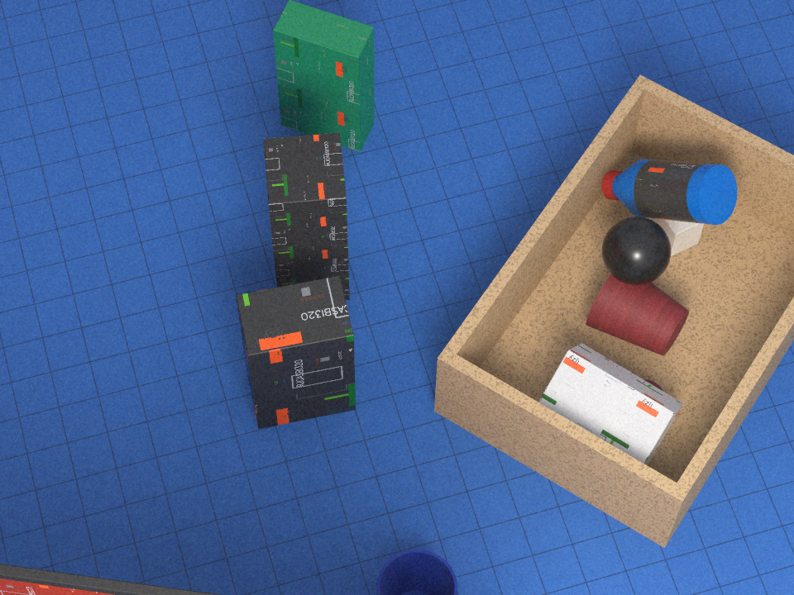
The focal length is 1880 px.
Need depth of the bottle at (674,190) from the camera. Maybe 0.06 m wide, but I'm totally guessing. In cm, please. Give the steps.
Physical size ~ 5.7 cm
Endpoints: (666, 219), (672, 161)
Size in pixels = sqrt((672 - 666)**2 + (219 - 161)**2) = 58 px
Depth = focal length * physical size / size in pixels = 1880 * 5.7 / 58 = 184.8 cm
